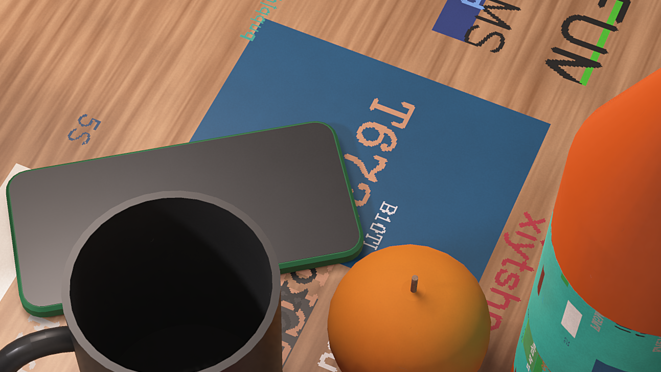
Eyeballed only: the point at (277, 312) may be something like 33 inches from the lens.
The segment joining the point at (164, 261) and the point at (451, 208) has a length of 5.9 inches.
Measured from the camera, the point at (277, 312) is 22.5 inches away.
